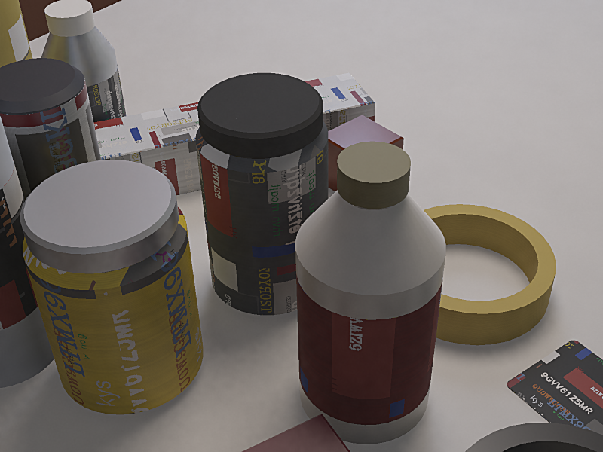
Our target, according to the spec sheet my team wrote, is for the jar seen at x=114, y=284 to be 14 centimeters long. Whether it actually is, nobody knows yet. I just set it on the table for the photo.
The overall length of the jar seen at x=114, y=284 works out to 12 centimeters.
